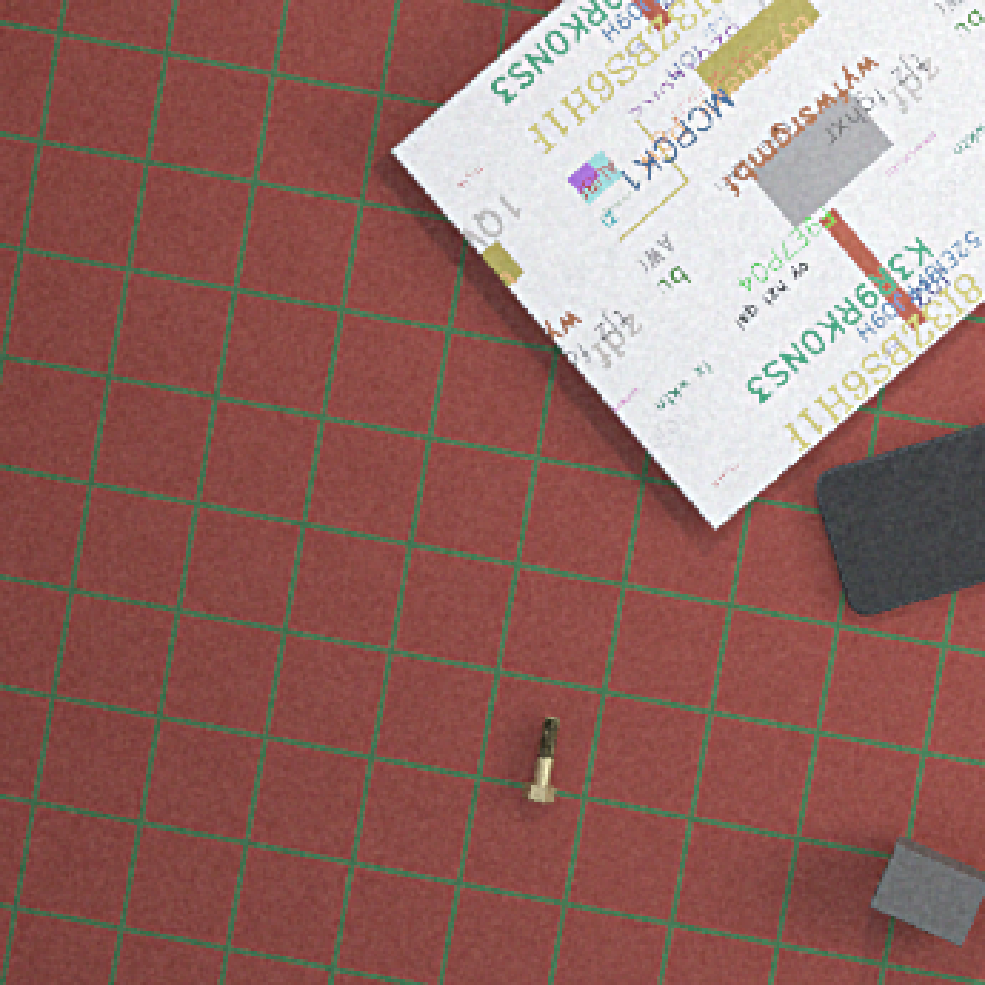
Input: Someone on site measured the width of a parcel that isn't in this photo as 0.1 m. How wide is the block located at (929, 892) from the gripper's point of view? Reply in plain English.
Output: The physical width of the block located at (929, 892) comes out to 0.04 m.
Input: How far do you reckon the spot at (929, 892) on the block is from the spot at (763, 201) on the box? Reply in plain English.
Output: Going straight from the spot at (929, 892) on the block to the spot at (763, 201) on the box covers 0.32 m.
